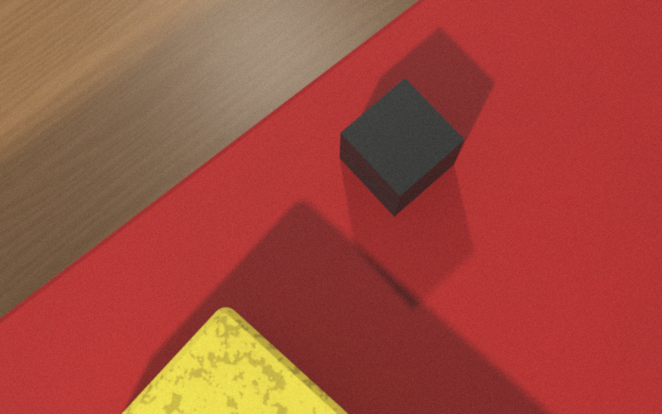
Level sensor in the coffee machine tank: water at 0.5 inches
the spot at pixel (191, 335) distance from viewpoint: 11.9 inches
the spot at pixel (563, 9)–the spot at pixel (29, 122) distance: 34.6 inches
